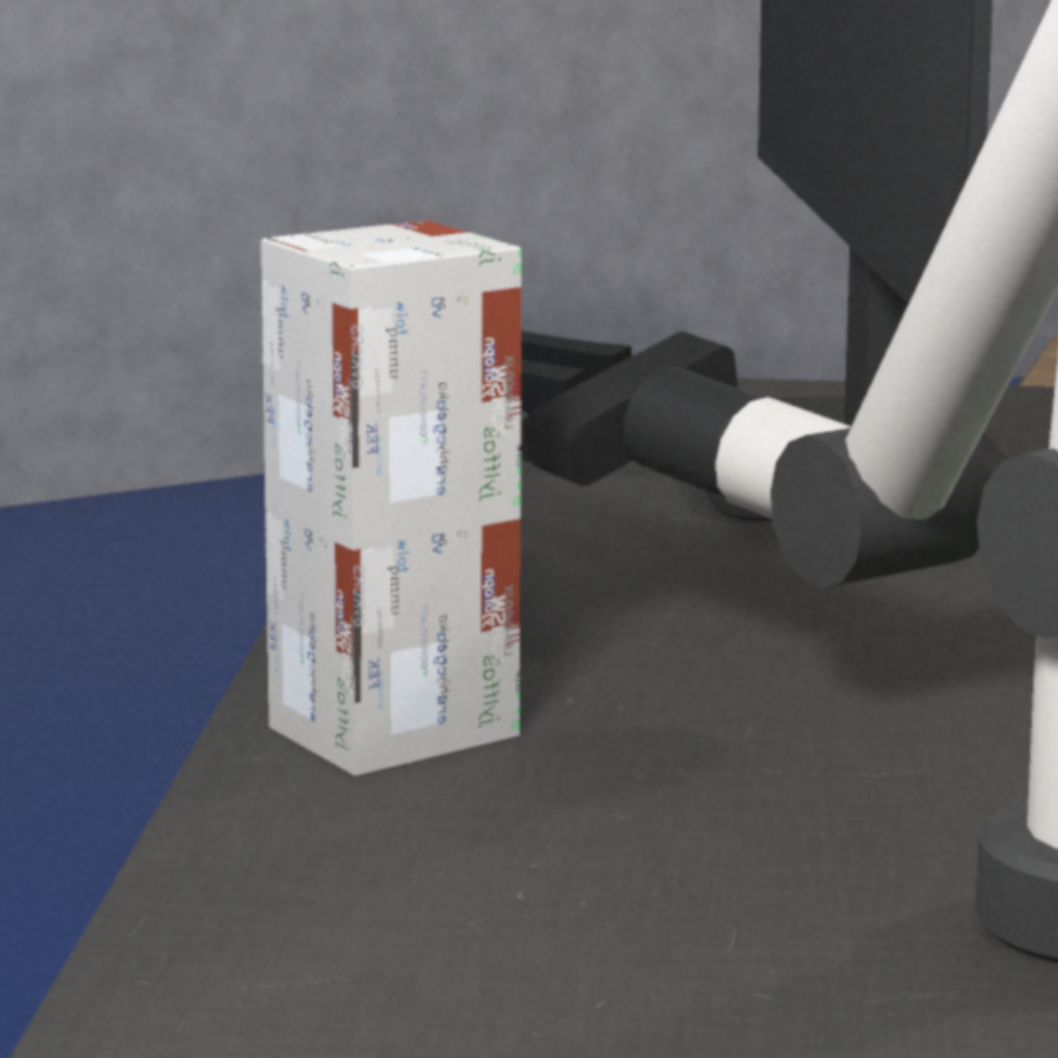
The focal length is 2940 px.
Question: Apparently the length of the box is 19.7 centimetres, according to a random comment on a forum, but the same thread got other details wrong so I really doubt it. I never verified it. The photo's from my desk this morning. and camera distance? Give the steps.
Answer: True span ~ 20.8 cm
Edges: (390, 226), (399, 765)
Apparent span = sqrt((399 - 390)**2 + (765 - 226)**2) = 539 px
Distance = focal length * true span / apparent span = 2940 * 20.8 / 539 = 113.5 cm
